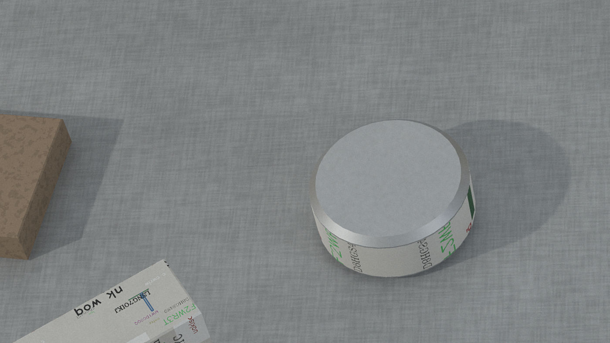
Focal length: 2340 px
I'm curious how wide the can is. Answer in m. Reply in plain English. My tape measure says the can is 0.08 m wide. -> 0.08 m wide.
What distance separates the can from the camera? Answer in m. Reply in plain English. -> 1.16 m.
